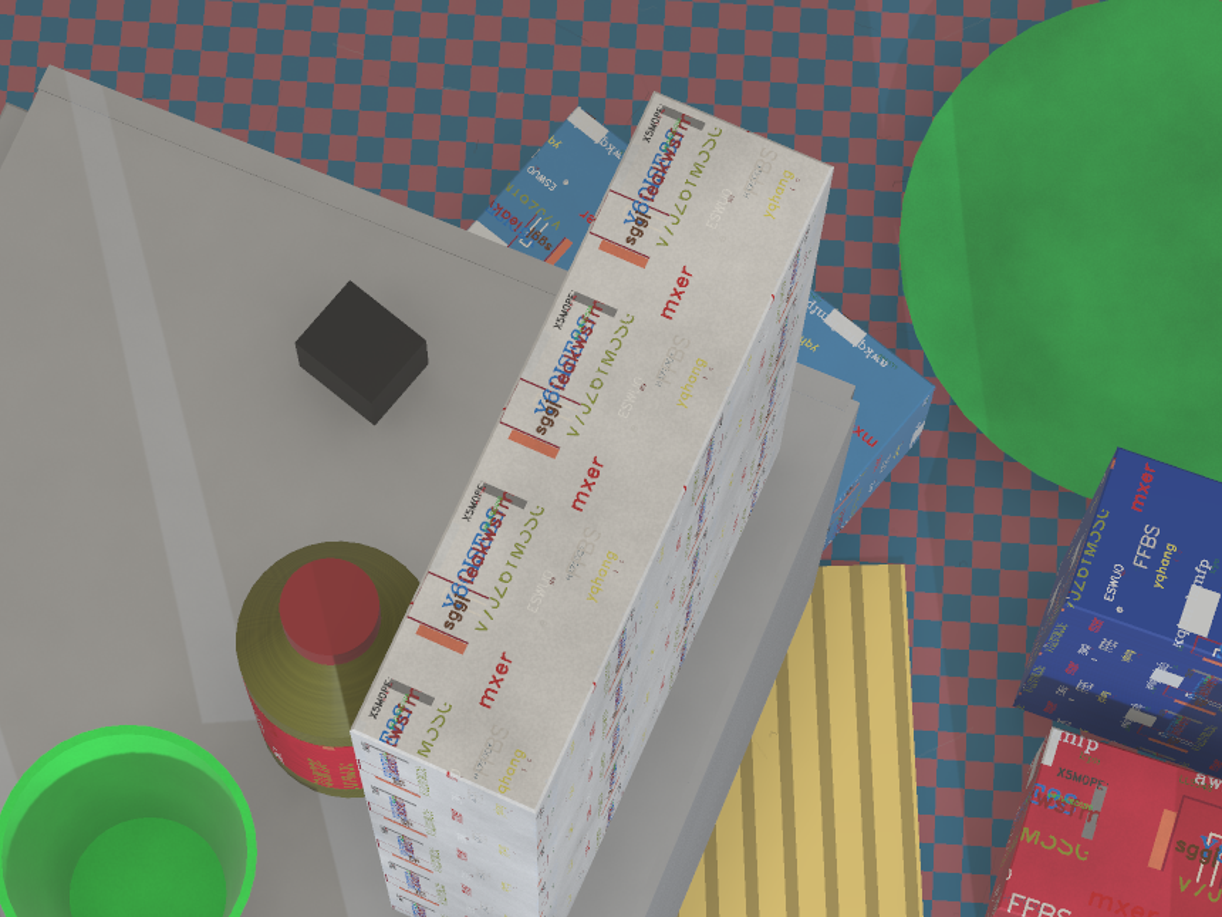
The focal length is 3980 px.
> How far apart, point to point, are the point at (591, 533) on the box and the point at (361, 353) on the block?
292 mm
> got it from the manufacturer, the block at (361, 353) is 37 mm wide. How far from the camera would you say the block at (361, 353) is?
1311 mm
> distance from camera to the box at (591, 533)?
1038 mm
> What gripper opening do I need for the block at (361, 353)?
37 mm
